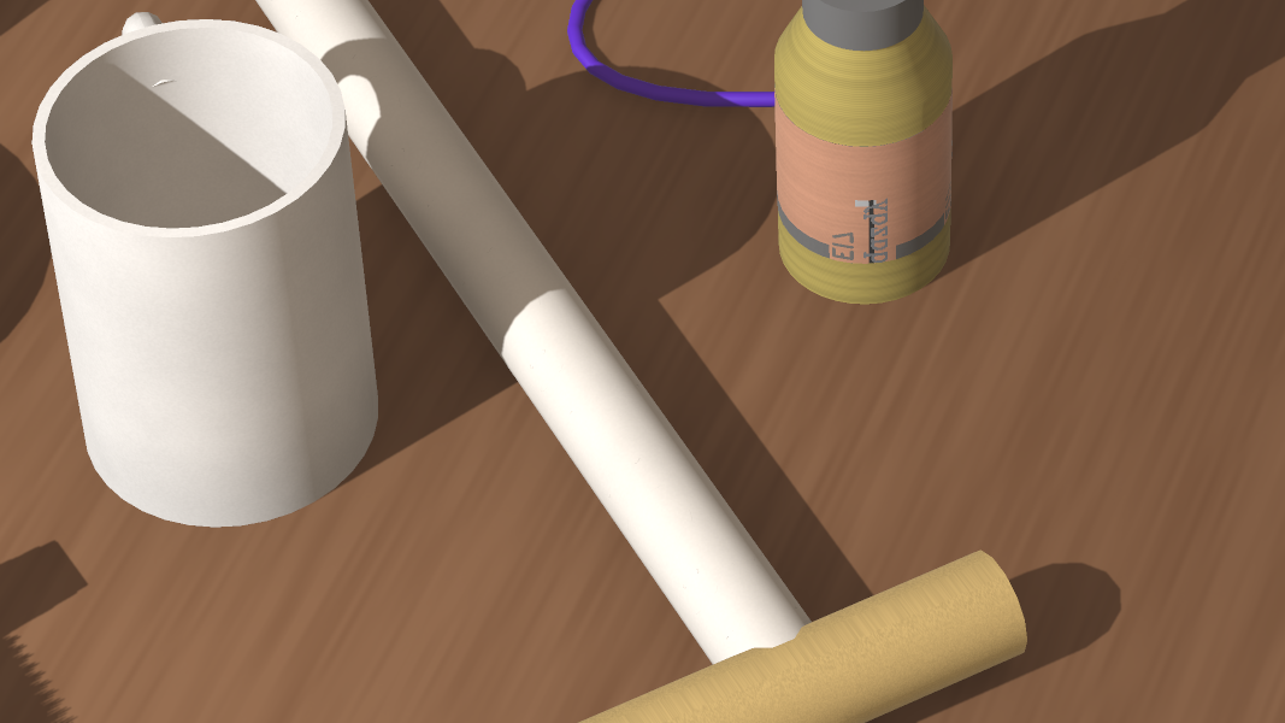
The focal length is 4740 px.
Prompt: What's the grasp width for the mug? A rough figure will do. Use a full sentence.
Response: The width of the mug is 7 centimetres.

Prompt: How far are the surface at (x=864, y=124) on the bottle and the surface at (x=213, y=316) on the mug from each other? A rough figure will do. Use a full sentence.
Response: The straight-line distance between the surface at (x=864, y=124) on the bottle and the surface at (x=213, y=316) on the mug is 17 centimetres.

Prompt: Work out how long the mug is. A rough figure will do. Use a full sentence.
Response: The longest visible dimension of the mug is 12 centimetres.

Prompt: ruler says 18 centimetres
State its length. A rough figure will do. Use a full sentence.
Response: The overall length of the mug works out to 18 centimetres.

